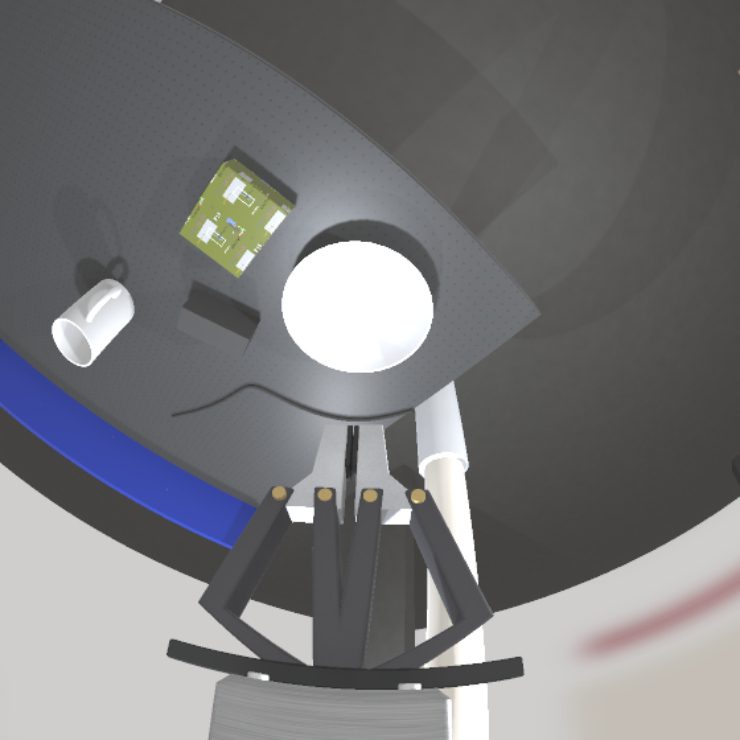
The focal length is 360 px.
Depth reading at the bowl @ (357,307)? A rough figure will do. Approximately 17 inches.
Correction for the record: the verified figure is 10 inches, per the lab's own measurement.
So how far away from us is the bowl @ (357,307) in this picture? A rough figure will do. 10 inches.
